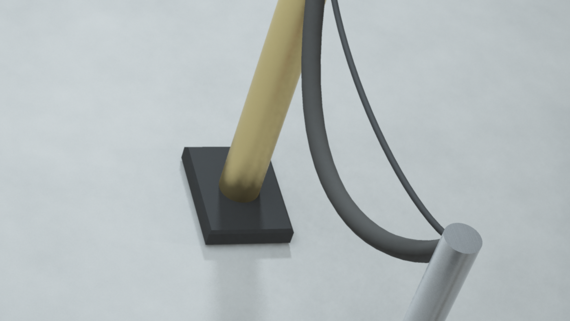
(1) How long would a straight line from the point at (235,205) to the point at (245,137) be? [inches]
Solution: approx. 2.4 inches
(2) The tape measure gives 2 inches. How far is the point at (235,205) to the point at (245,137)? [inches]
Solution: 2 inches
